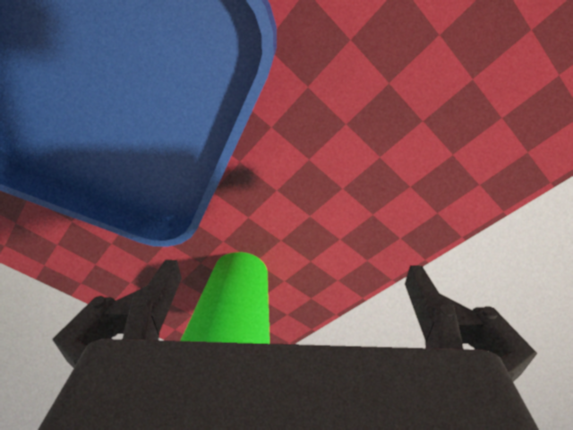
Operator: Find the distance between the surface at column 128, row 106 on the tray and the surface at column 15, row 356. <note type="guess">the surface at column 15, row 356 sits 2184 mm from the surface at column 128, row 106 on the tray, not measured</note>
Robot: 2495 mm
